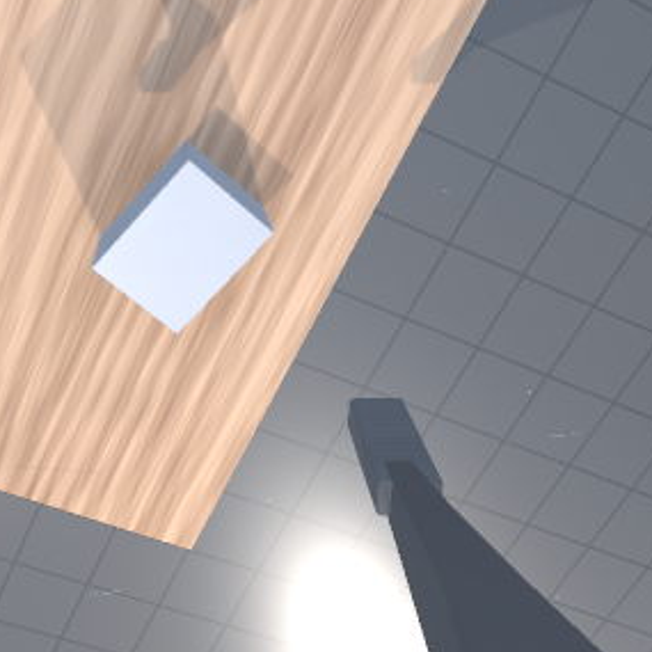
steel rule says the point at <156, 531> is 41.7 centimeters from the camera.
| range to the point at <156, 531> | 41.7 centimeters. |
